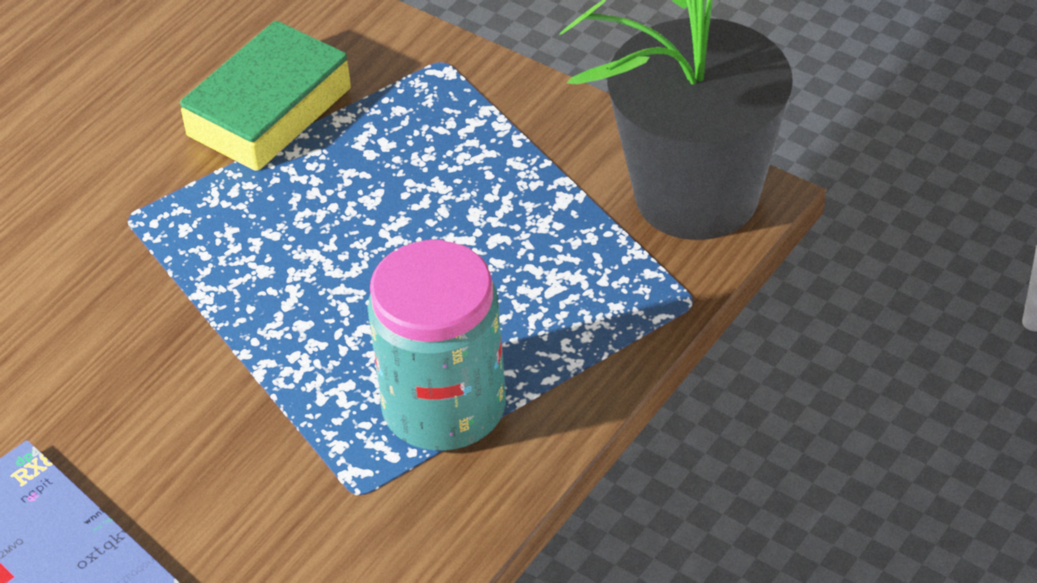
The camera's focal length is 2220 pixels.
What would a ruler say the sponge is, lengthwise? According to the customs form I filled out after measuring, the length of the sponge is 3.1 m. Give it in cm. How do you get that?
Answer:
3.1 m can't be right, so I'll go by the picture.
Distance ≈ 164.5 cm
Endpoints: (208, 145), (322, 42)
Size in pixels = √((322 − 208)² + (145 − 42)²) = 154 px
Real size = distance × size in pixels / focal length = 164.5 × 154 / 2220 = 11.4 cm
